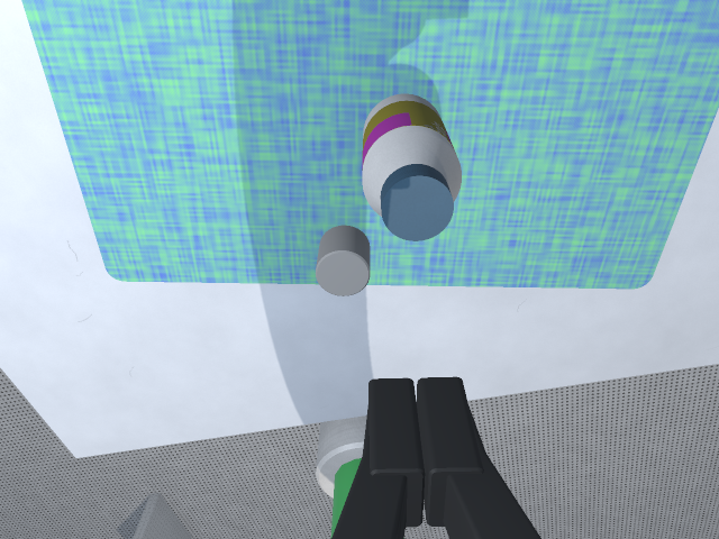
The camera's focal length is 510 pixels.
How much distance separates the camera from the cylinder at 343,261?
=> Approx. 0.3m
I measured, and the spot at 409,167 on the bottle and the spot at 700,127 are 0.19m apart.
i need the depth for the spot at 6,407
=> Approx. 1.57m
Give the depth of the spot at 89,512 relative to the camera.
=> Approx. 1.88m
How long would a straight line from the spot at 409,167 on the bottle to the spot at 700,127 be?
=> 0.19m
